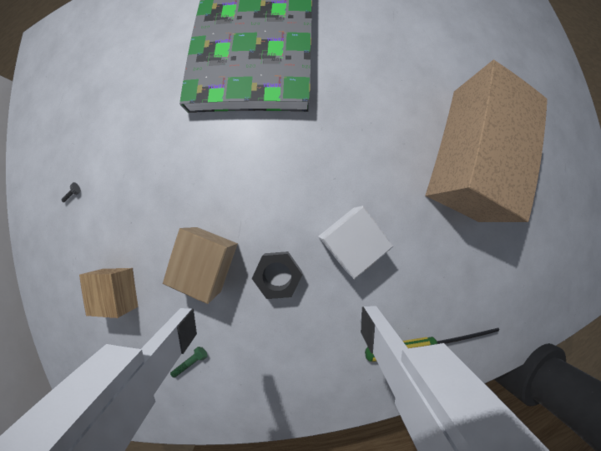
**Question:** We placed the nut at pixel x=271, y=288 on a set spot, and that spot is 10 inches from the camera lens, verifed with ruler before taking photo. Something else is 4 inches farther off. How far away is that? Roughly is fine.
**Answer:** 14 inches

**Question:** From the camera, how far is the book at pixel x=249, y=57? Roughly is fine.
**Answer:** 10 inches

